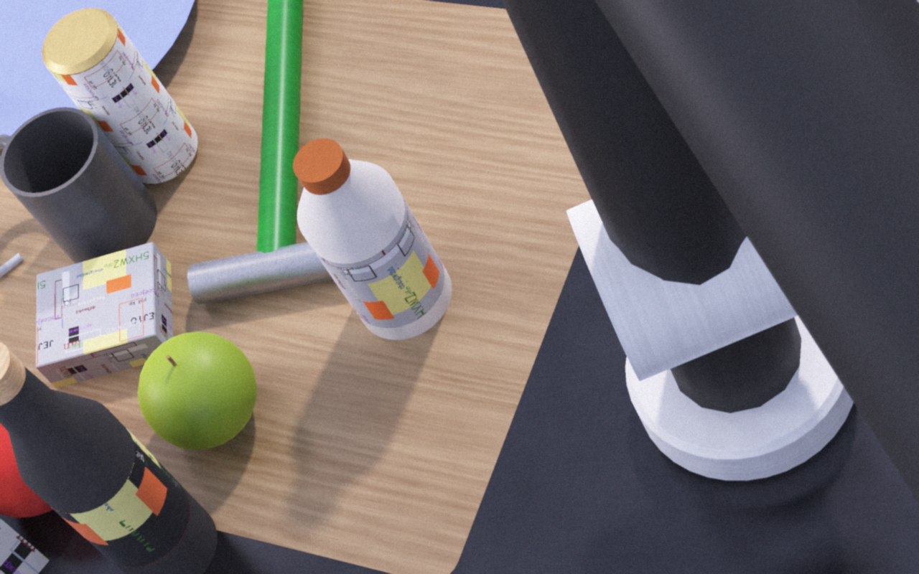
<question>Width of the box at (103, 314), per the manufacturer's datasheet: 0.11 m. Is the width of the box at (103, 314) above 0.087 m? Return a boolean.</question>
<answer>true</answer>
